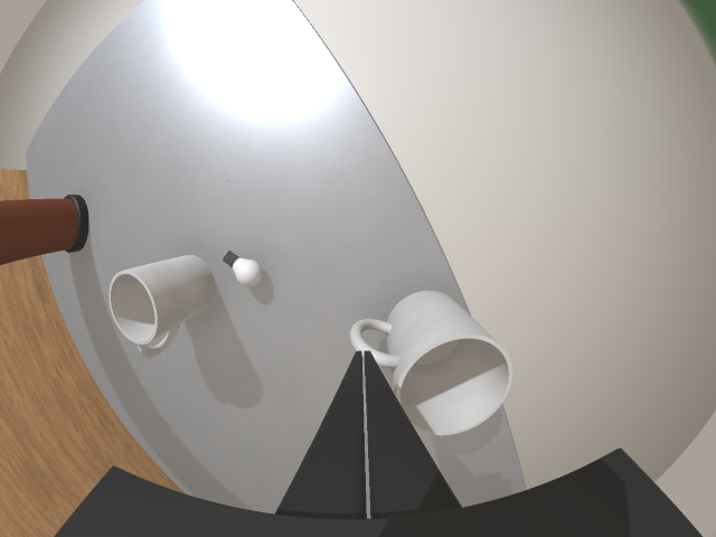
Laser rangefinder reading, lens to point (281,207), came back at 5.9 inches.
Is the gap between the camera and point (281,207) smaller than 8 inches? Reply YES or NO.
YES
